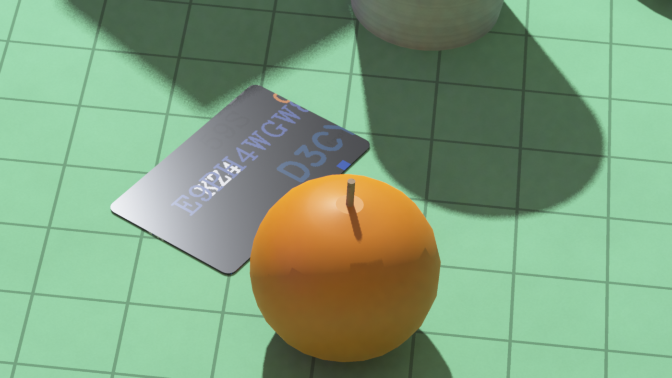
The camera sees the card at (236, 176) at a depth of 897 mm.
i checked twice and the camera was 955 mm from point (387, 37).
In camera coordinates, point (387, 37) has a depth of 955 mm.
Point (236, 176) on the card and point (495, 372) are 126 mm apart.
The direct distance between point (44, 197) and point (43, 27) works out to 94 mm.
